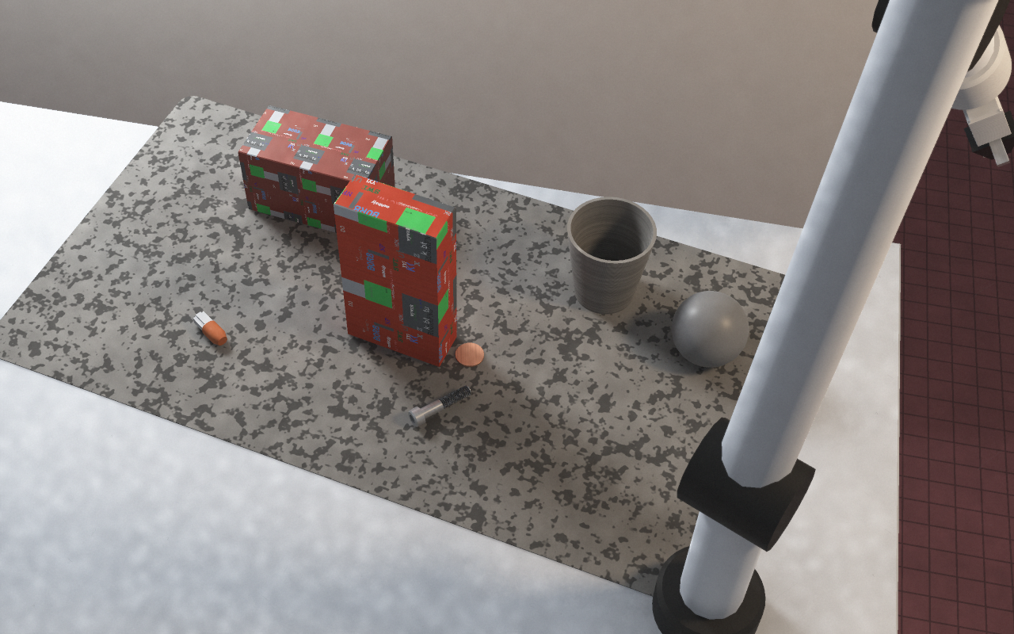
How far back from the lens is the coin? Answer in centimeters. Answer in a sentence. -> Measured from the camera, the coin is 115.9 cm away.
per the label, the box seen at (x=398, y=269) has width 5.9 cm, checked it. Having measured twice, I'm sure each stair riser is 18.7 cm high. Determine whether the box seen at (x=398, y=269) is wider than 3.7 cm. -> Yep
